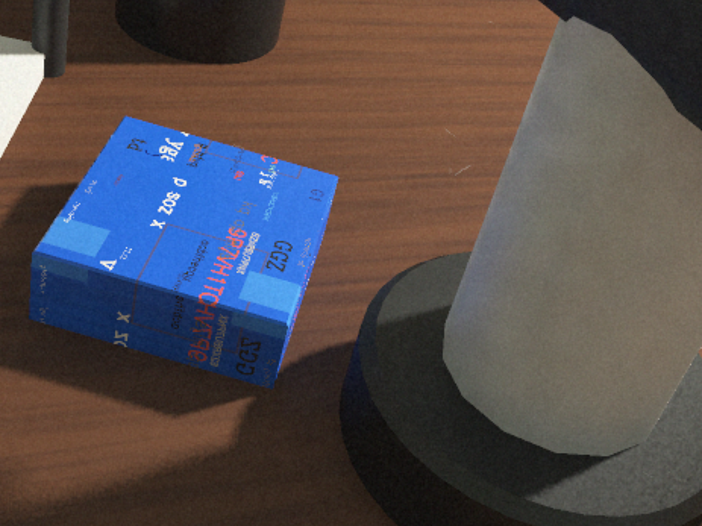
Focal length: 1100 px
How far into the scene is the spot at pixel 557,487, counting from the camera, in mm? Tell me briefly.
Around 287 mm.
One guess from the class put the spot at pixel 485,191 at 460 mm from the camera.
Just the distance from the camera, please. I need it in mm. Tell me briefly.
Approximately 452 mm.
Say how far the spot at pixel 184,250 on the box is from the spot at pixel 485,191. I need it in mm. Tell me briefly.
~158 mm
